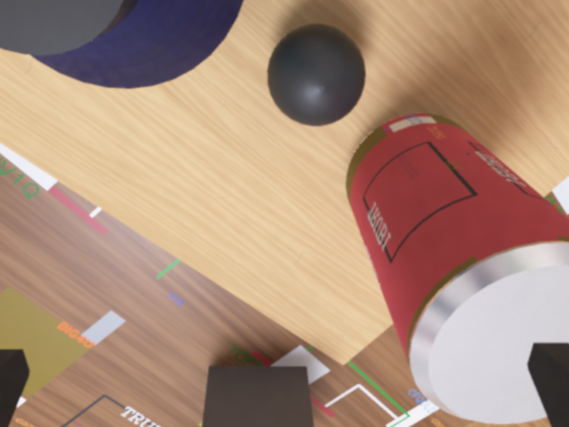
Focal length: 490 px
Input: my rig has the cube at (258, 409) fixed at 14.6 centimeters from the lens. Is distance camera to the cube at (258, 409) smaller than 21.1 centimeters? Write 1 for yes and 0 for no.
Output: 1
